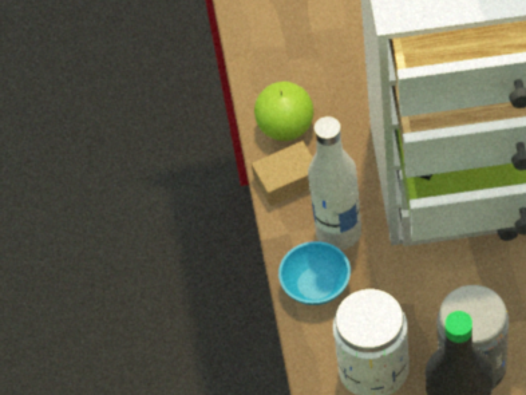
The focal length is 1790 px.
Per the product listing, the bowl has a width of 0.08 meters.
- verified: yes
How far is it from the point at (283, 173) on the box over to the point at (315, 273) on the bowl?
about 0.13 meters

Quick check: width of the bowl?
0.08 meters

